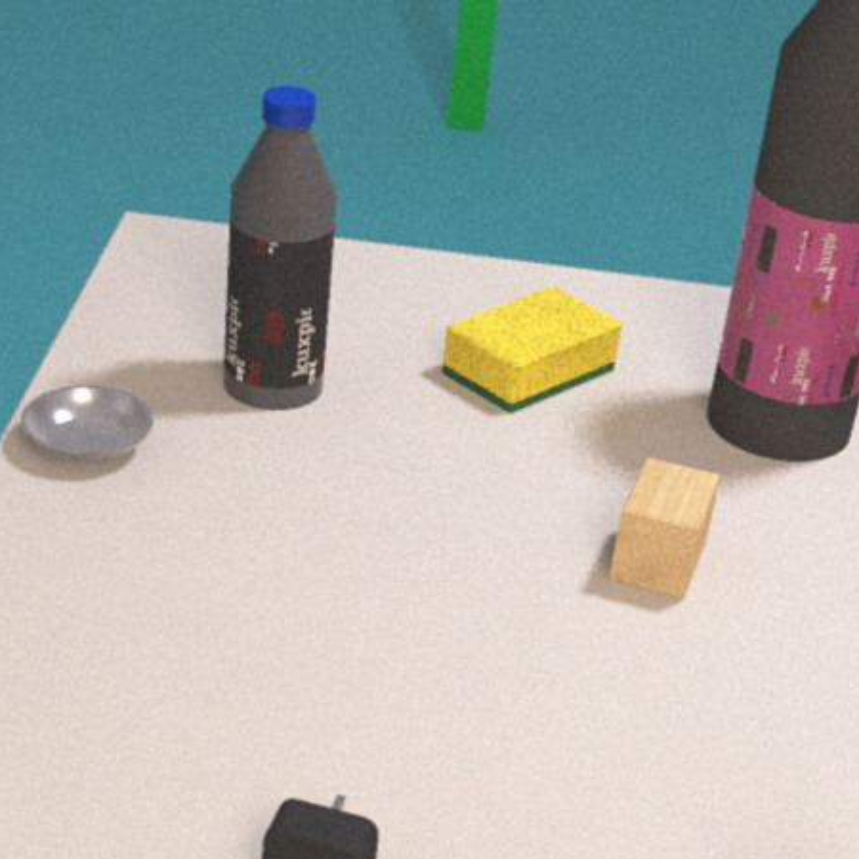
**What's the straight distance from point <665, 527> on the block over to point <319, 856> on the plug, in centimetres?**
31.1 centimetres.

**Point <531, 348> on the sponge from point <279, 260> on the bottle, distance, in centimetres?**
17.2 centimetres.

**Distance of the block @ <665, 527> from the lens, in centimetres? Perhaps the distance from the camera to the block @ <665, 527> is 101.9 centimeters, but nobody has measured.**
107 centimetres.

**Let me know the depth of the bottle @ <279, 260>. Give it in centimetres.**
116.8 centimetres.

